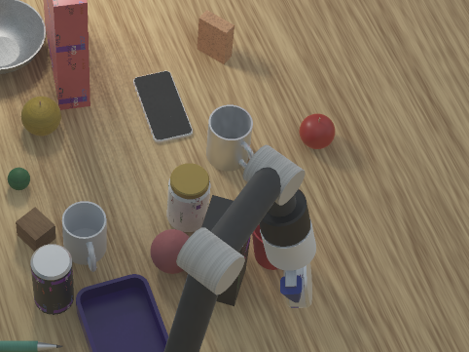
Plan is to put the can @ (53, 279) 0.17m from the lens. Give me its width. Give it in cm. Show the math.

Distance ≈ 223.4 cm
Opposite edges: (32, 281), (72, 277)
Size in pixels = √((72 − 32)² + (281 − 277)²) = 40 px
Focal length ≈ 1400 px
Real size = distance × size in pixels / focal length = 223.4 × 40 / 1400 = 6.4 cm
